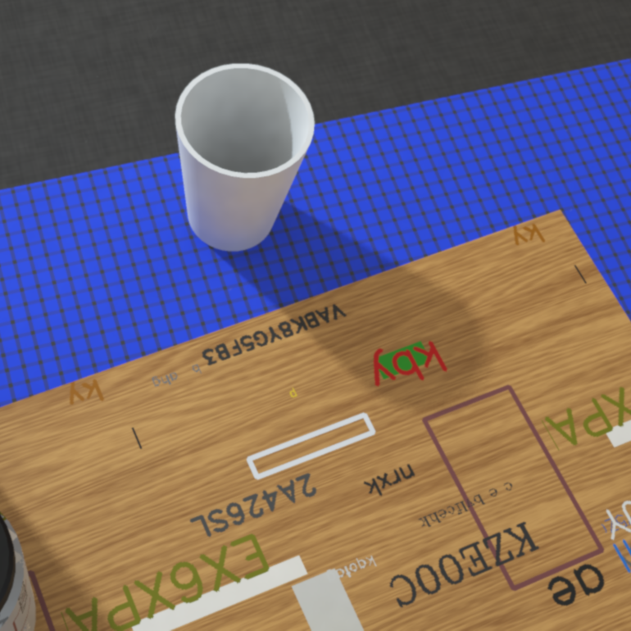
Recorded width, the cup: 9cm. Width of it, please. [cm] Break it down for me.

Real size = 9.0 cm (as stated)
Answer: 9.0 cm
